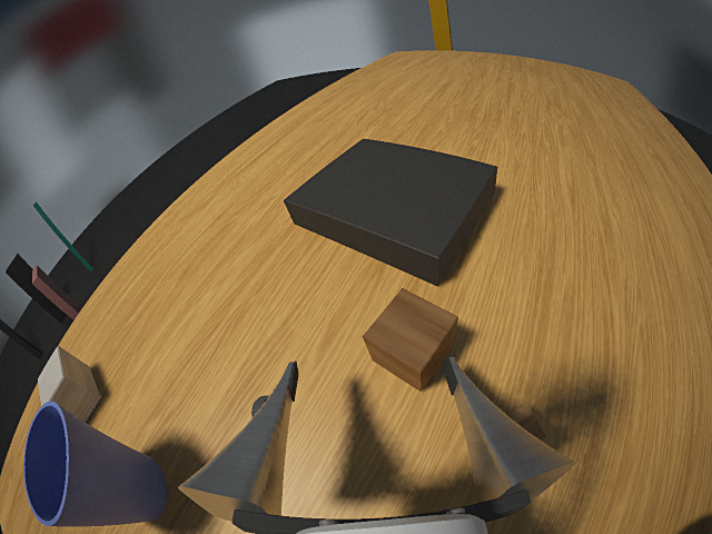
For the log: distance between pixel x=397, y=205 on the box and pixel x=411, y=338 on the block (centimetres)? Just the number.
11.4
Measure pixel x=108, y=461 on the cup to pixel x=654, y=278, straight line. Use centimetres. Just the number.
41.4
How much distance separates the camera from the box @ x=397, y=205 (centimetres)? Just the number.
21.9
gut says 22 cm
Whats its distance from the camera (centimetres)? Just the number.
21.9
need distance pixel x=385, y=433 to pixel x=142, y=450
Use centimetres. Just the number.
19.2
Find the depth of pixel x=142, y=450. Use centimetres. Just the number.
15.3
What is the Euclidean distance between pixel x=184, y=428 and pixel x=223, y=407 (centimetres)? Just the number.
4
